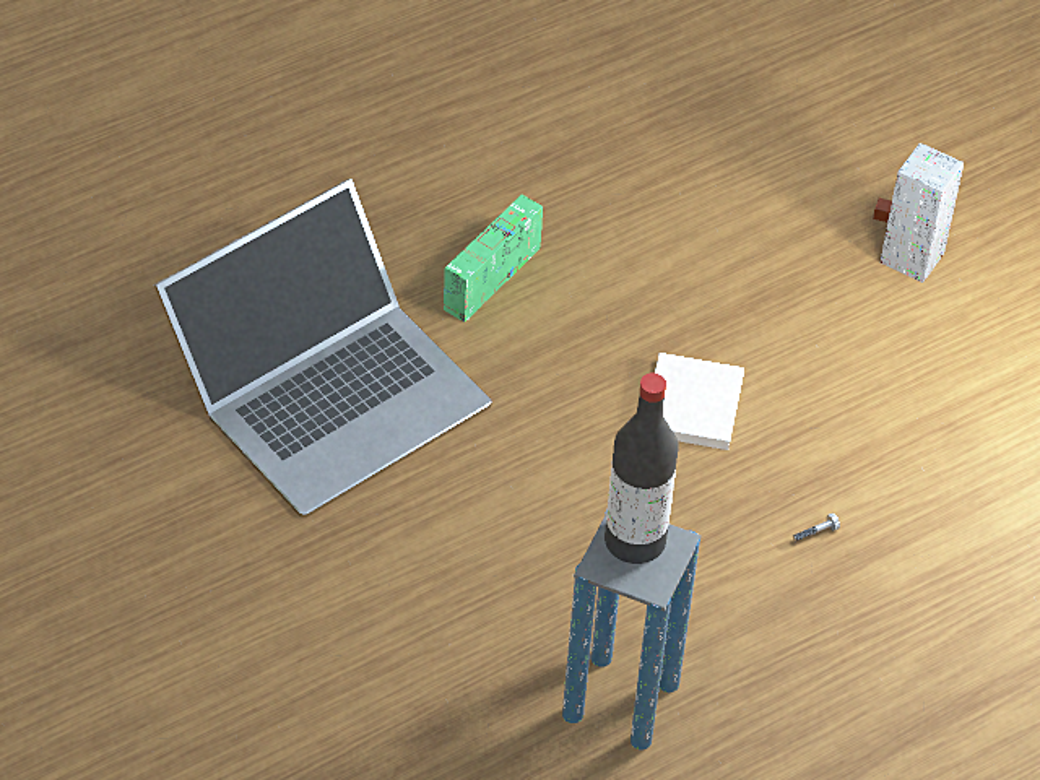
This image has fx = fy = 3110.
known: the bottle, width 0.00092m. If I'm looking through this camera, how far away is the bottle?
3.65m
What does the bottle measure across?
It looks closer to 0.07m, so I'd double-check that 0.00092m.
